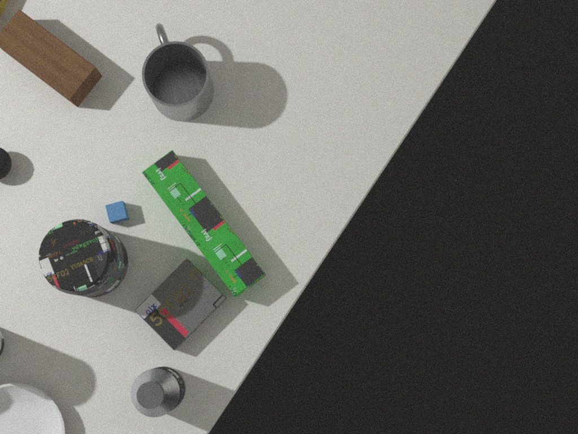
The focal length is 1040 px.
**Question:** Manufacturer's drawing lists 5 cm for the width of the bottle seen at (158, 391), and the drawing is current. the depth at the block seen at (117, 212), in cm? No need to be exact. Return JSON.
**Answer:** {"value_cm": 120}

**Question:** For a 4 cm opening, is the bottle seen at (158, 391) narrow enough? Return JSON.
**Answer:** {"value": false}

